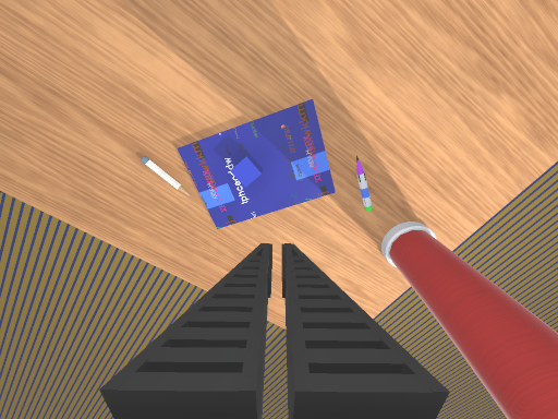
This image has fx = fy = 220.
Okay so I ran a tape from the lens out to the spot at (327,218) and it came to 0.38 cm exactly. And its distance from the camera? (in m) It looks closer to 0.38 m, so I'd double-check that 0.38 cm.
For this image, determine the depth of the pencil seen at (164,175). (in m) 0.337 m.
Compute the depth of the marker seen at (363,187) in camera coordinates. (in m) 0.346 m.
